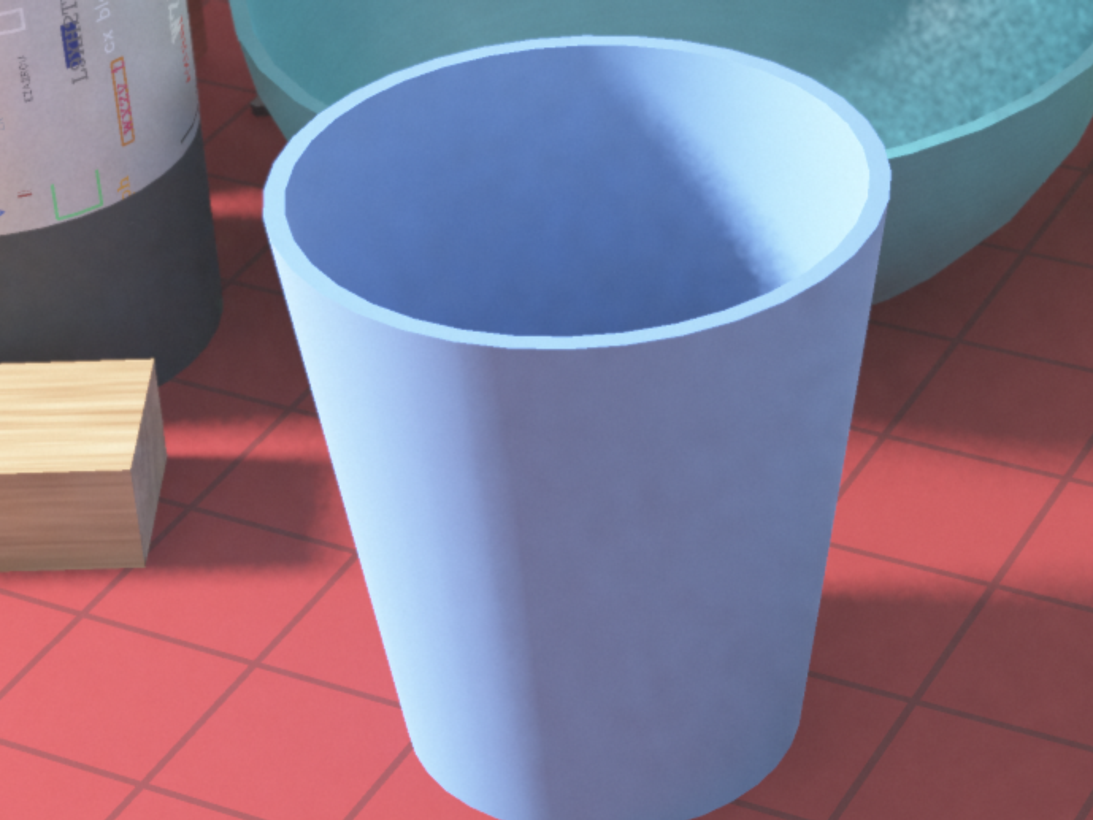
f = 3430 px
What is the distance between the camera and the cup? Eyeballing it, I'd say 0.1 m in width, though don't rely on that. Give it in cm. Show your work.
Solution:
Real span ≈ 7.7 cm
Endpoints: (345, 500), (862, 354)
Span in pixels = sqrt((862 - 345)^2 + (500 - 354)^2) = 537 px
Depth = focal length * real span / span in pixels = 3430 * 7.7 / 537 = 49.2 cm
